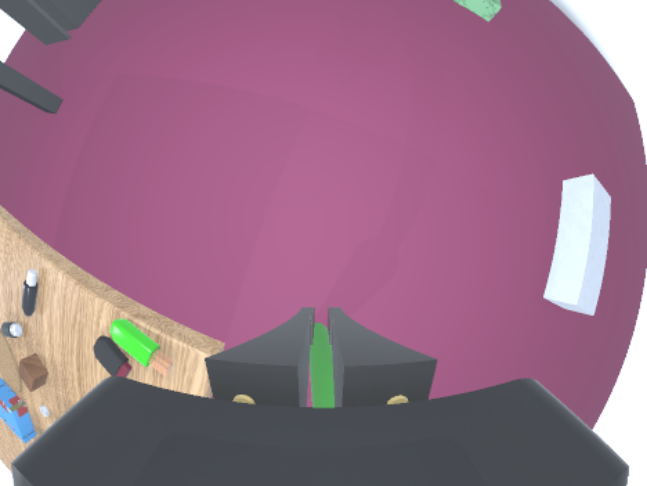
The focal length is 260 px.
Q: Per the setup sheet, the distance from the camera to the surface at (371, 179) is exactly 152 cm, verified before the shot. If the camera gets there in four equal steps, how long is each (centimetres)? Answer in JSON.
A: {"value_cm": 38}
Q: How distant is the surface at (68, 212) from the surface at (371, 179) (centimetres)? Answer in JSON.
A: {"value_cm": 232.6}
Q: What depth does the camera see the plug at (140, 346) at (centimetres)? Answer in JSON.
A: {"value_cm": 18.1}
